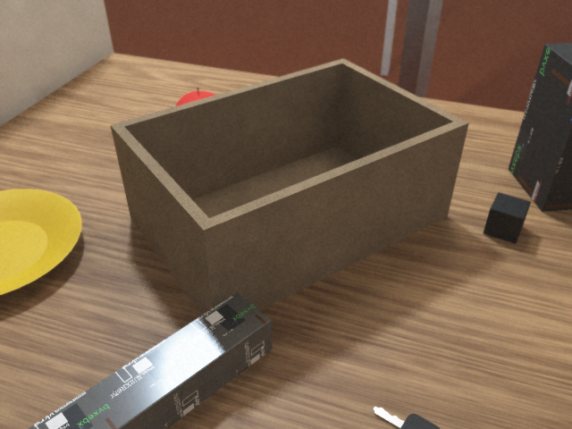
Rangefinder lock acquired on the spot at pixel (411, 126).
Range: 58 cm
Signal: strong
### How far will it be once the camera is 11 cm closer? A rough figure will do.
47 cm

